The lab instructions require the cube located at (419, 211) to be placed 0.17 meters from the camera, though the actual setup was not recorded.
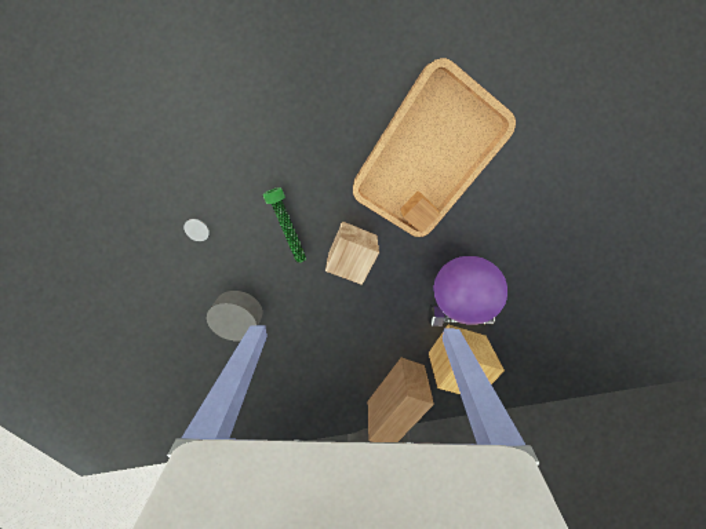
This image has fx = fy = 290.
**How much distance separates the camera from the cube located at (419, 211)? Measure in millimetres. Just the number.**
211

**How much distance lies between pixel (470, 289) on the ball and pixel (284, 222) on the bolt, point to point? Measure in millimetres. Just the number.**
153

